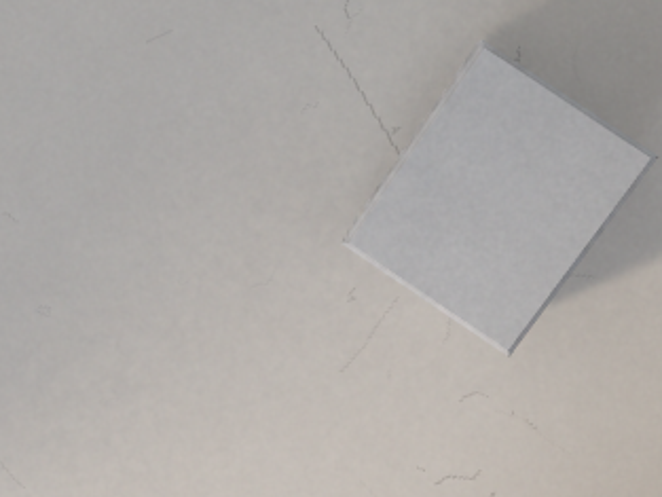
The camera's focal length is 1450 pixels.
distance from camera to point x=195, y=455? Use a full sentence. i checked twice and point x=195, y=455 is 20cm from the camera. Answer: The z-distance from the camera to point x=195, y=455 is 20cm.
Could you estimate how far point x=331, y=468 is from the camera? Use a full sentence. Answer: The distance from the camera to point x=331, y=468 is 19.9cm.
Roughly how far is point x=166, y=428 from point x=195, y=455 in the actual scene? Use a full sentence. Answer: Measured point to point, point x=166, y=428 and point x=195, y=455 are 0.6cm apart.
